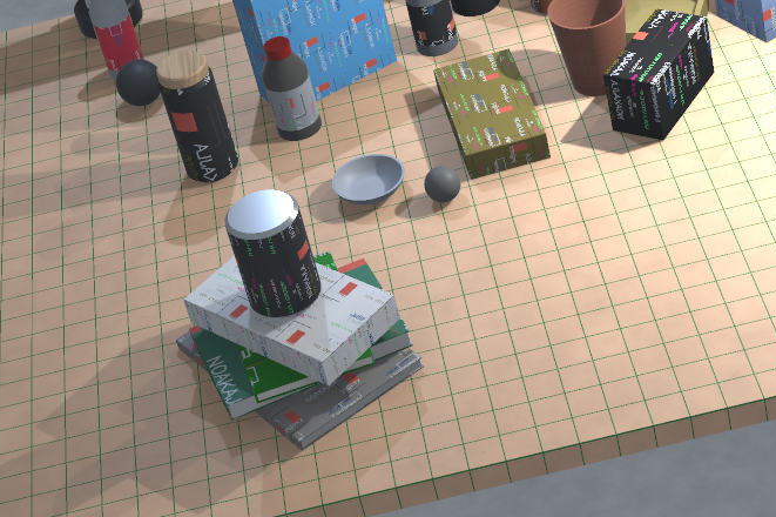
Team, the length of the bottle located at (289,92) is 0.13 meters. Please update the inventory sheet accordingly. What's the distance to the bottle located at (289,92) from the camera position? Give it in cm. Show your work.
Real size = 13.0 cm, as given
Opposite edges: (274, 37), (303, 139)
Apparent size = √((303 − 274)² + (139 − 37)²) = 106 px
Focal length ≈ 2190 px
Distance = focal length × real size / apparent size = 2190 × 13.0 / 106 = 268.6 cm
